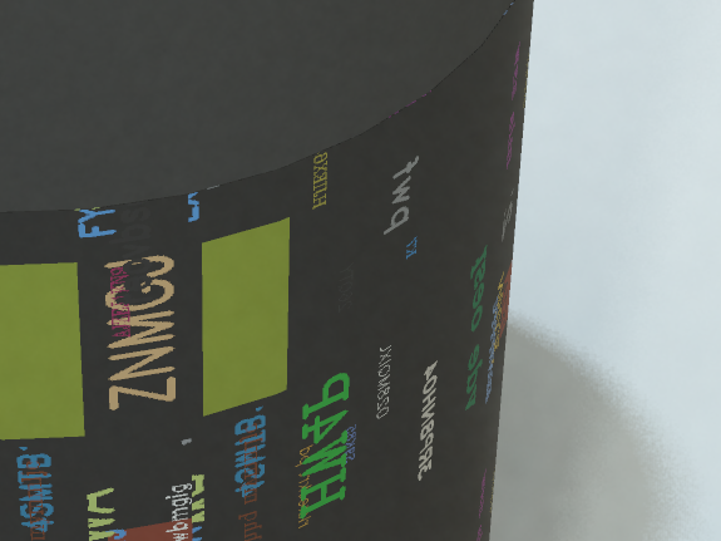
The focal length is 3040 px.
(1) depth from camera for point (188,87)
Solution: 22.5 cm.
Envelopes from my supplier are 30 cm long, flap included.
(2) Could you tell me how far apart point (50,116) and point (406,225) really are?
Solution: 3.8 cm.
